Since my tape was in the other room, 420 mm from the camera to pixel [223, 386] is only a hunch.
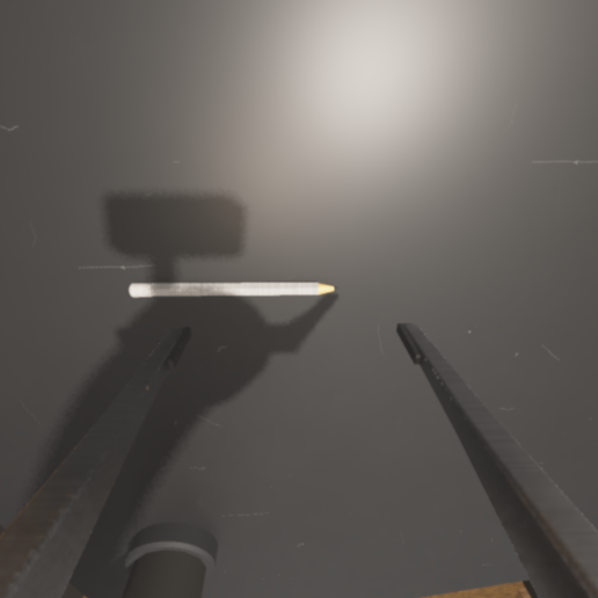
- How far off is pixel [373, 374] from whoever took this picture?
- Approx. 238 mm
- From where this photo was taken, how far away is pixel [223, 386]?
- Approx. 234 mm
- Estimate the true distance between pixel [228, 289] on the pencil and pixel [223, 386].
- Approx. 87 mm
